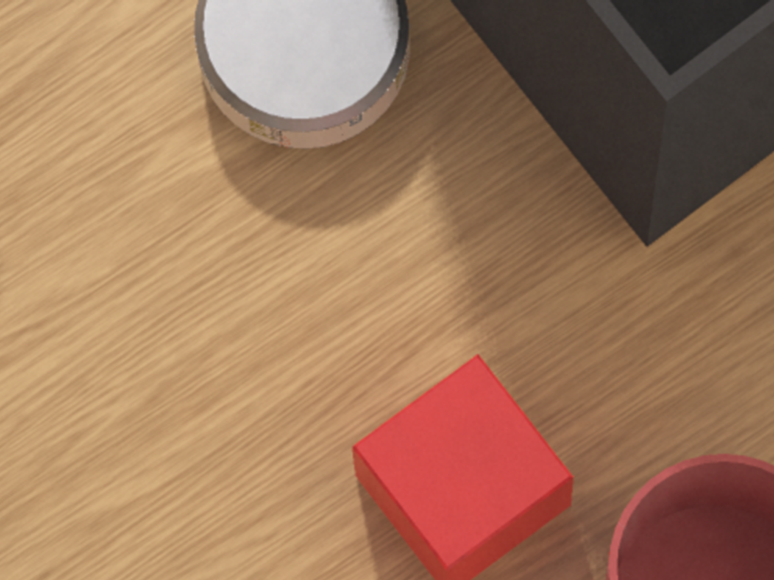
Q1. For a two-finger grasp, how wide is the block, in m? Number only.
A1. 0.07

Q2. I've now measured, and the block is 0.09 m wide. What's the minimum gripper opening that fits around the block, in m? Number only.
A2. 0.09

